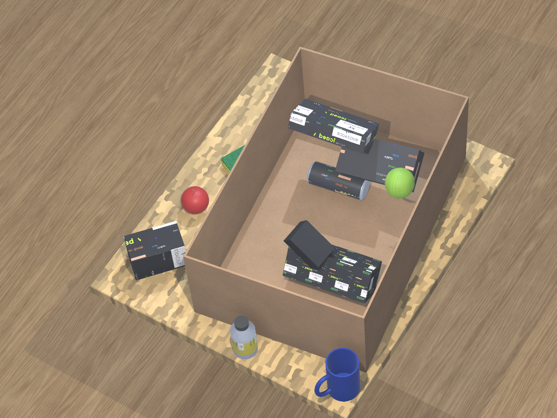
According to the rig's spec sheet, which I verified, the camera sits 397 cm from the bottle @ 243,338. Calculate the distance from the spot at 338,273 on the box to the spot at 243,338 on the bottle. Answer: 29 cm
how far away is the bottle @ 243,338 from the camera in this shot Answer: 397 cm
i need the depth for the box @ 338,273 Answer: 406 cm
